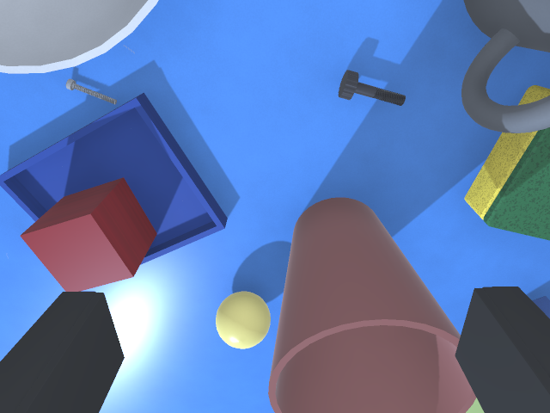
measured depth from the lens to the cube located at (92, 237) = 19.4 centimetres
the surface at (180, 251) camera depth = 25.7 centimetres
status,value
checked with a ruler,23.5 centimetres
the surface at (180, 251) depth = 23.5 centimetres
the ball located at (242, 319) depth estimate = 22.2 centimetres
